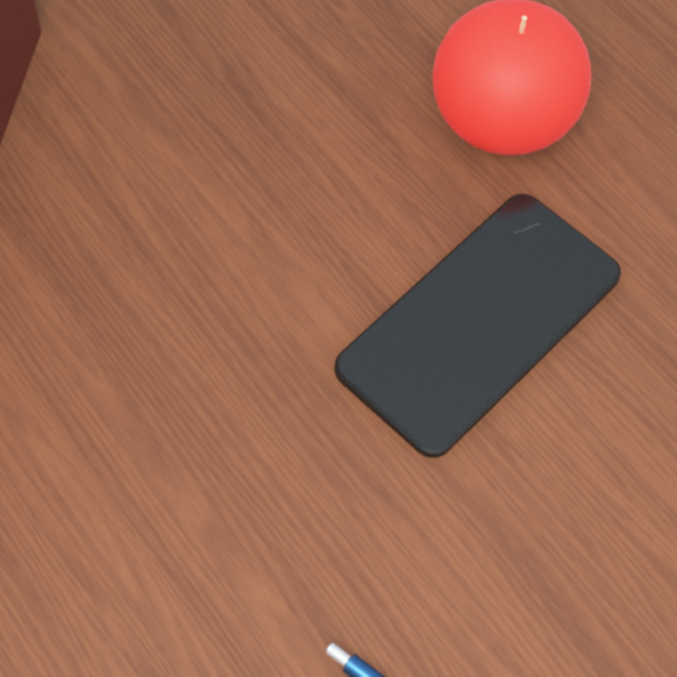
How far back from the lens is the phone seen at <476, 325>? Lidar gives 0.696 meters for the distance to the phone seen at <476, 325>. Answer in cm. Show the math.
Distance = 69.6 cm, as given
So the depth is 69.6 cm.
